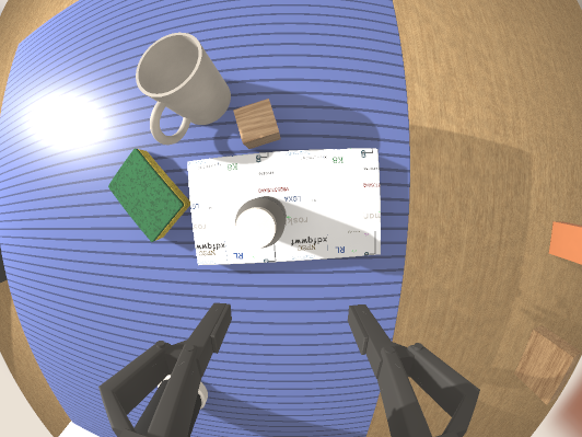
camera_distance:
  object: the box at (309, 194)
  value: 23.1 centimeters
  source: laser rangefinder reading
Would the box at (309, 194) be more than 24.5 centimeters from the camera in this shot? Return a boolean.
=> False
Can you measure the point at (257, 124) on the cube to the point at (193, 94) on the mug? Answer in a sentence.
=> It comes to 6.6 centimeters.
